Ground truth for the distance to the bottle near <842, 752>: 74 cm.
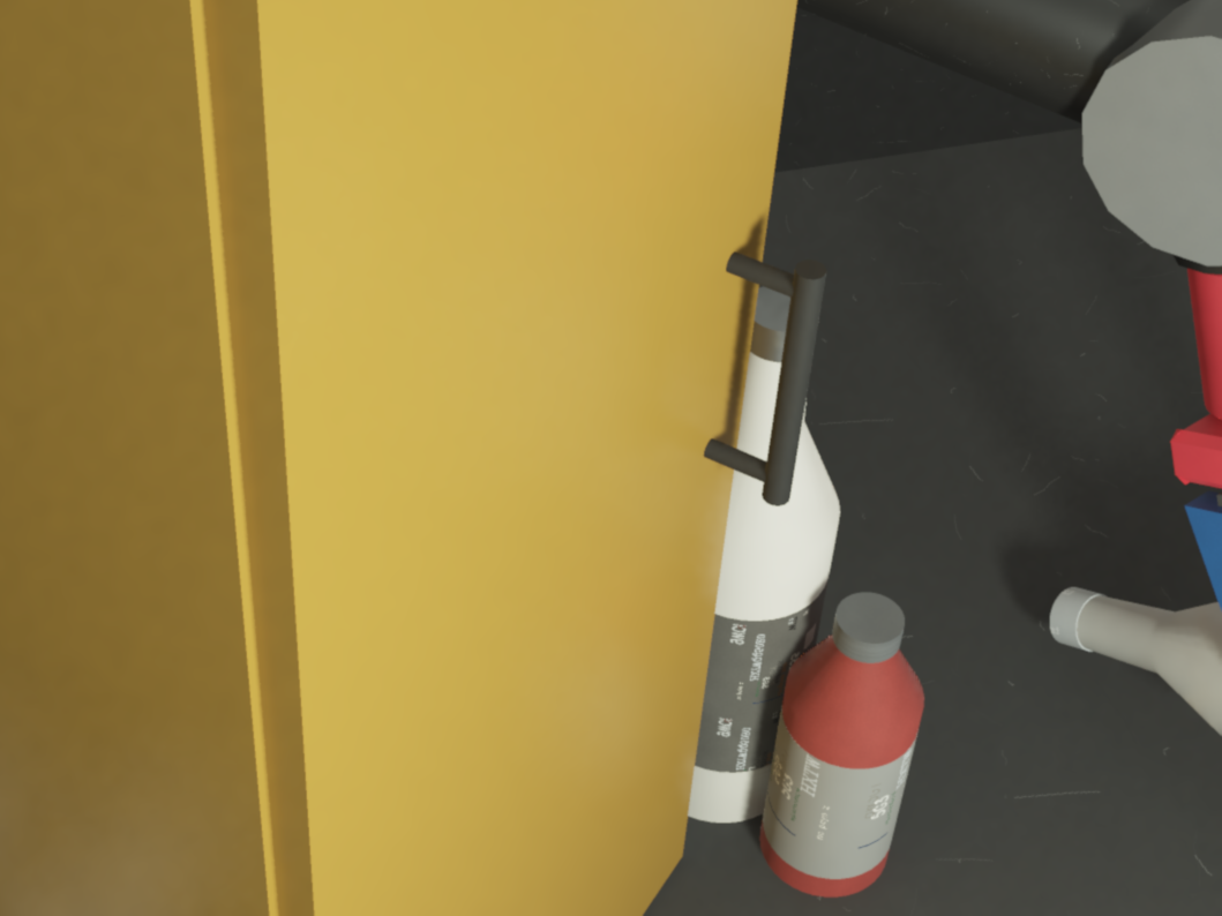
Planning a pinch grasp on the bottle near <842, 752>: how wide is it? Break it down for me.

Depth ≈ 74.0 cm, as given
Endpoints: (777, 730), (911, 757)
Apparent size = √((911 - 777)² + (757 - 730)²) = 137 px
Focal length ≈ 2240 px
Real size = depth · apparent size / focal length = 74.0 · 137 / 2240 = 4.5 cm
